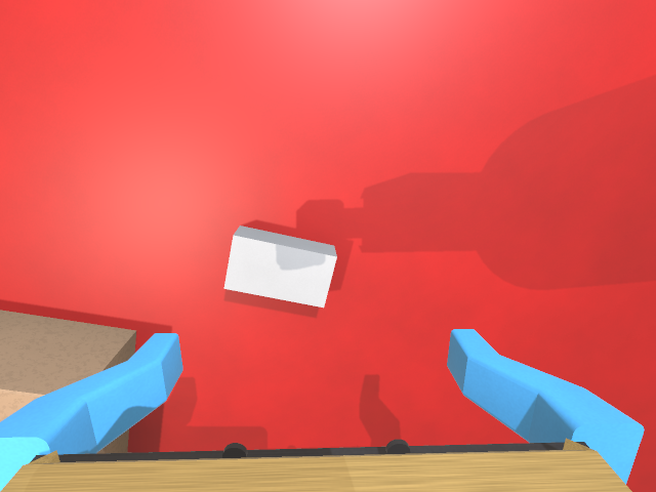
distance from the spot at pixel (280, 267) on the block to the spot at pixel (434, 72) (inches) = 5.2
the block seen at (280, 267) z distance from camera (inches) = 8
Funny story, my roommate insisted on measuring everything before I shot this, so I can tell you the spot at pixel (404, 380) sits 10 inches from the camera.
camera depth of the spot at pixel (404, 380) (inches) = 10
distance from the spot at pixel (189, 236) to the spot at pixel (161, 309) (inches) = 2
